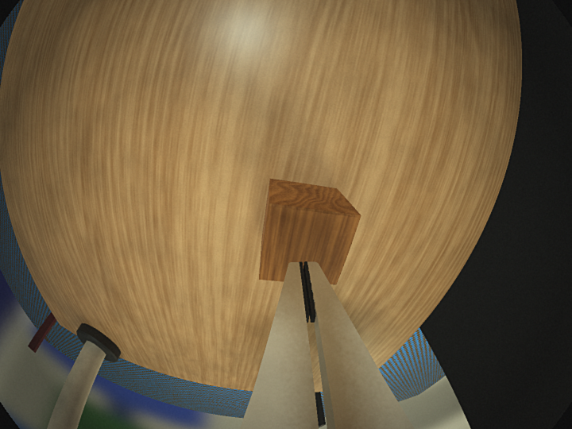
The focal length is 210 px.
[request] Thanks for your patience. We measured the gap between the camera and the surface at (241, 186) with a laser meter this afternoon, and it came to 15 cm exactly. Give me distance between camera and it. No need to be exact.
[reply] The surface at (241, 186) is at a depth of 15 cm.
